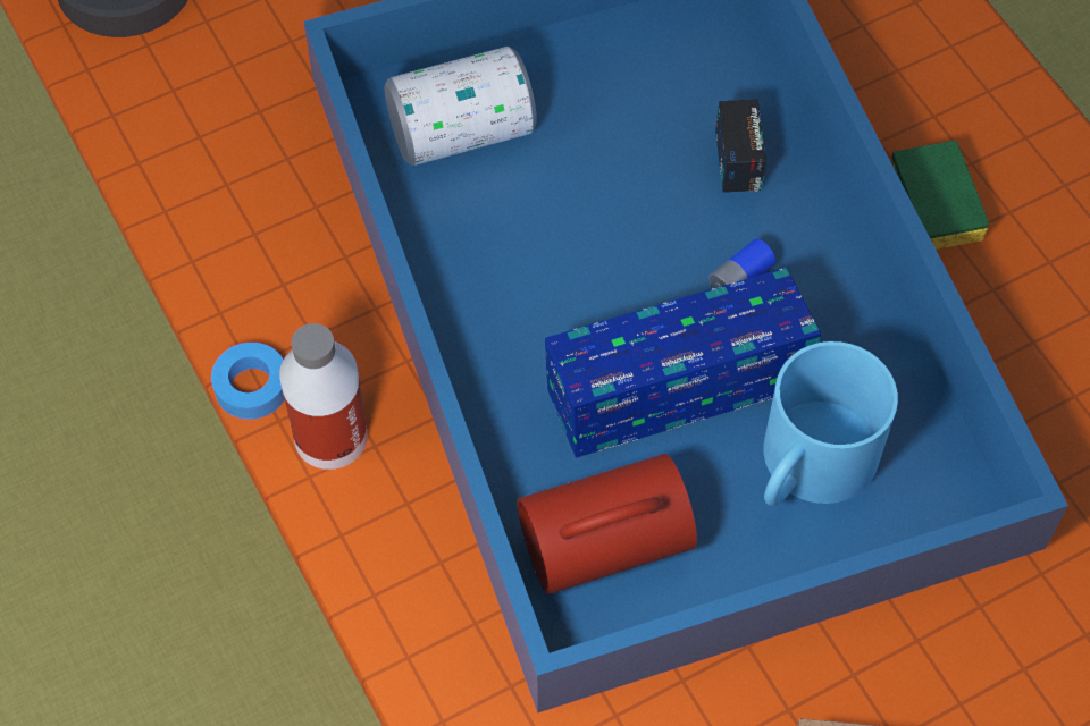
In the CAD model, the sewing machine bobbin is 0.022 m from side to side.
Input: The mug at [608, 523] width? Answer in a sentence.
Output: Measured across, the mug at [608, 523] comes to 0.07 m.
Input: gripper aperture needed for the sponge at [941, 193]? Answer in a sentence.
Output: Edge to edge, the sponge at [941, 193] spans 0.05 m.
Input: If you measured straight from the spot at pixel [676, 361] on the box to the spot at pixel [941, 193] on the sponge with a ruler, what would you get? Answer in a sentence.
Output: Going straight from the spot at pixel [676, 361] on the box to the spot at pixel [941, 193] on the sponge covers 0.3 m.
